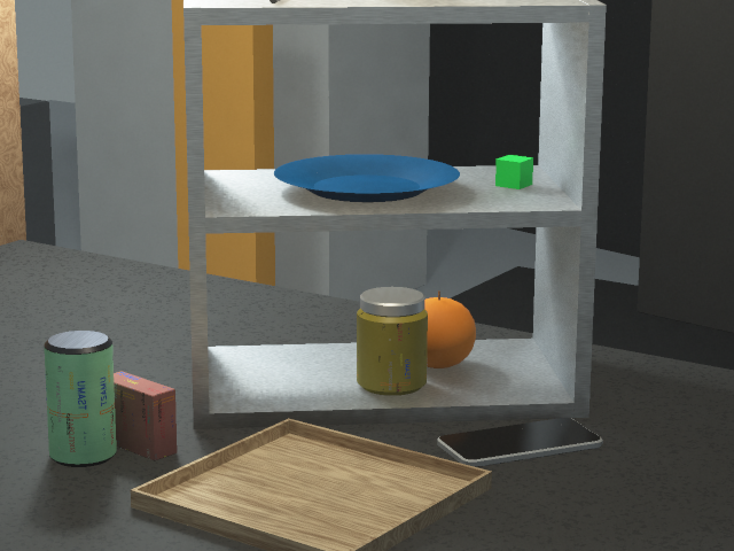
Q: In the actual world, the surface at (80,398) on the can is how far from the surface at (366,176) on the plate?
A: 0.43 meters
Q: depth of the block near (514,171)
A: 1.86 meters
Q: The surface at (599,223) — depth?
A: 5.33 meters
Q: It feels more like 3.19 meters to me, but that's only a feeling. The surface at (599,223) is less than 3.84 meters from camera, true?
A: no
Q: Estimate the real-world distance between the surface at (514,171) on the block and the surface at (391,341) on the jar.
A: 0.23 meters
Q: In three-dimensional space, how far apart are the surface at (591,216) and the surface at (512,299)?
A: 1.52 meters
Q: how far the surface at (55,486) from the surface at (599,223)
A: 3.84 meters
